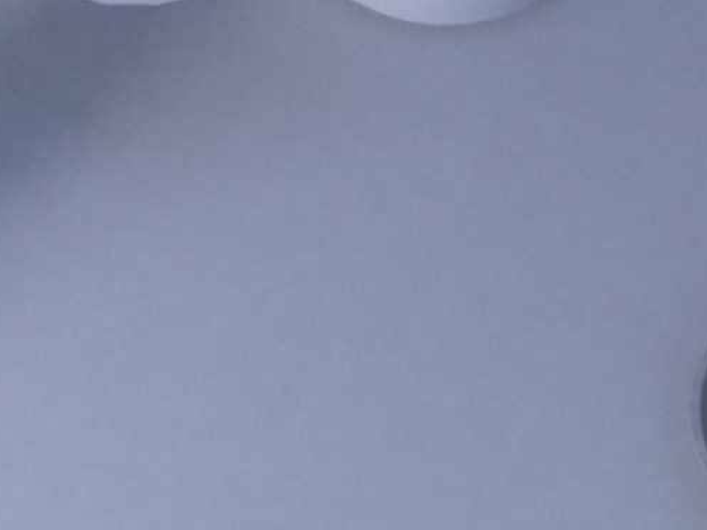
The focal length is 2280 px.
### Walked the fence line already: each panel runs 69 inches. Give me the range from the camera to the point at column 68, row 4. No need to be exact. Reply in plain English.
It's 32 inches away.

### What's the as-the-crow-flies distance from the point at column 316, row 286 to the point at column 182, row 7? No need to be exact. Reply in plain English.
roughly 5 inches

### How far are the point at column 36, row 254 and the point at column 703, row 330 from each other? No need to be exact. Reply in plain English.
The distance is about 9 inches.

